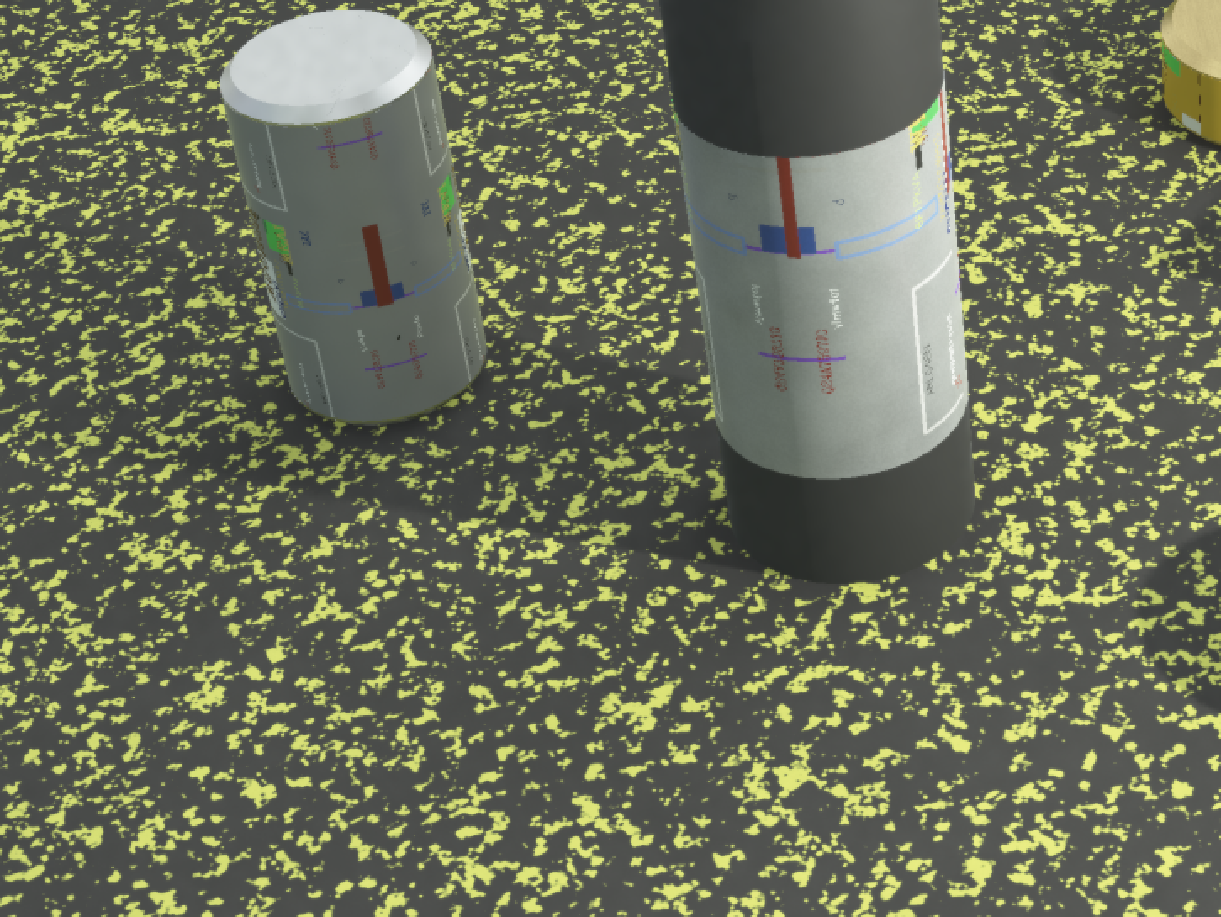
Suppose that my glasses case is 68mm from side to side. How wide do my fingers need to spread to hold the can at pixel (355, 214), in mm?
approximately 64mm
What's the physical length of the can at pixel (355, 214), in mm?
approximately 133mm
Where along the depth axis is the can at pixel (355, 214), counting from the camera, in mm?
approximately 924mm
